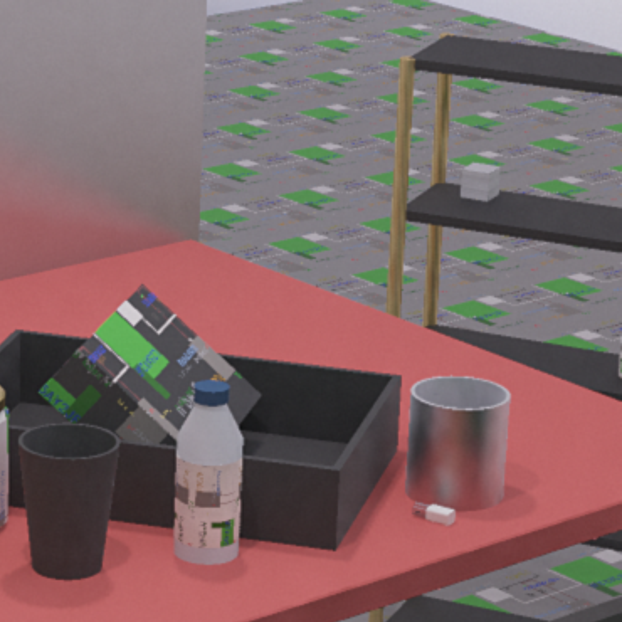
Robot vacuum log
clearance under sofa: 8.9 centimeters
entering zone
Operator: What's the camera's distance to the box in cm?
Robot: 273 centimeters
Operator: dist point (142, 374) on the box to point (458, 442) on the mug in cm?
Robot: 29 centimeters
